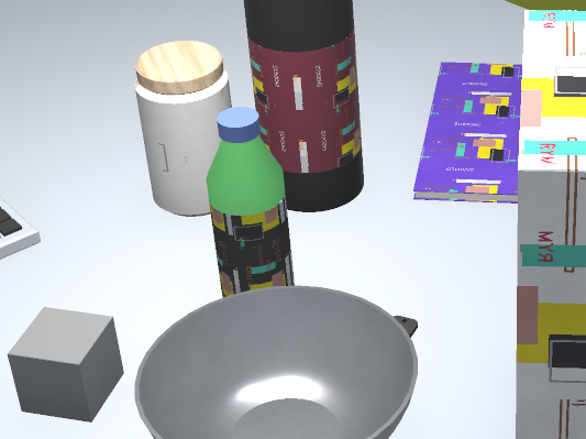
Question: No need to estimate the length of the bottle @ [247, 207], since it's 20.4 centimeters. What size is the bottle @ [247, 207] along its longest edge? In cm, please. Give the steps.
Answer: Real size = 20.4 cm (as stated)
There's nothing to calculate: the length is 20.4 cm.
